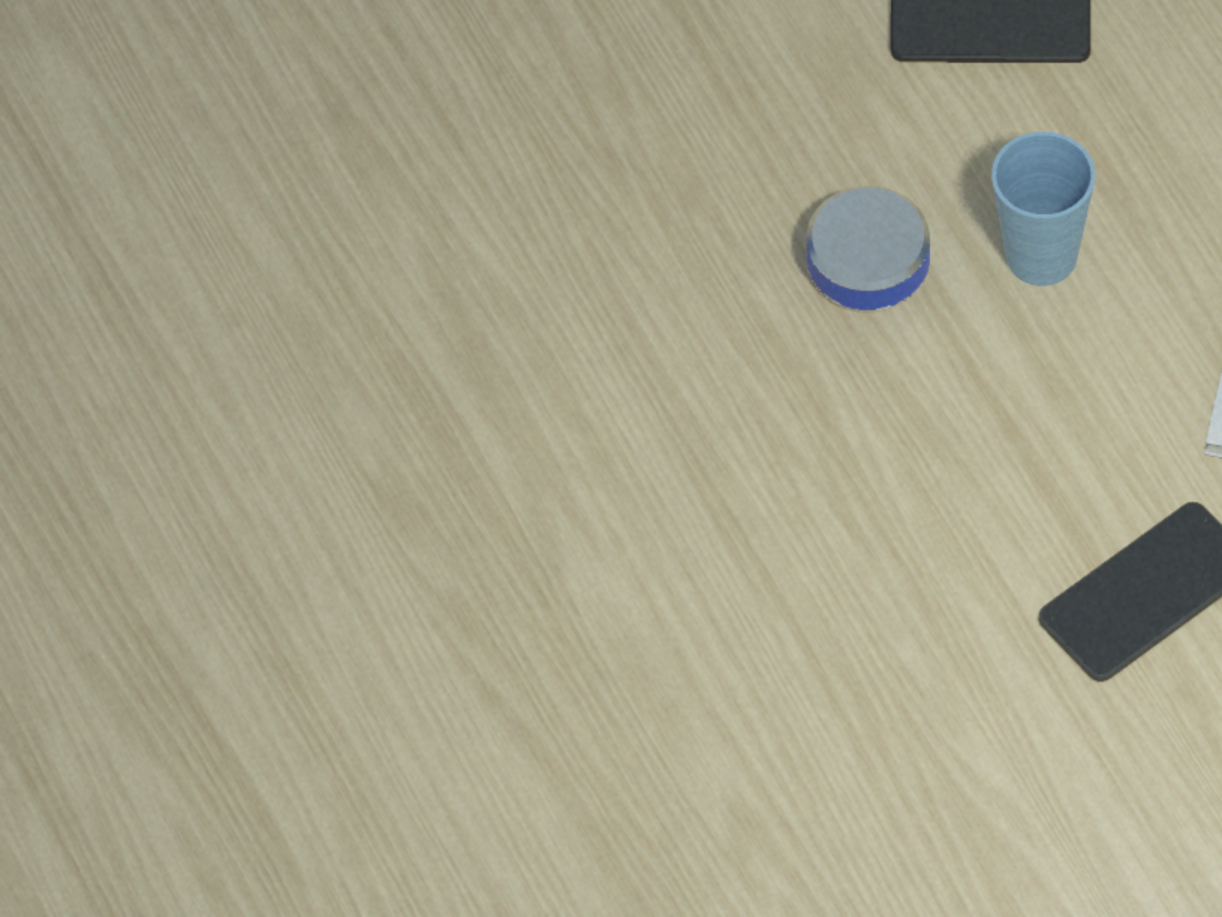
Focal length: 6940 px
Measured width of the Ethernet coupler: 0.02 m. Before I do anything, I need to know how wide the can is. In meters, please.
0.08 m

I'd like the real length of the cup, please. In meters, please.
0.11 m

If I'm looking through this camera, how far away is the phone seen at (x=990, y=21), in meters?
4.88 m

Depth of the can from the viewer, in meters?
4.75 m

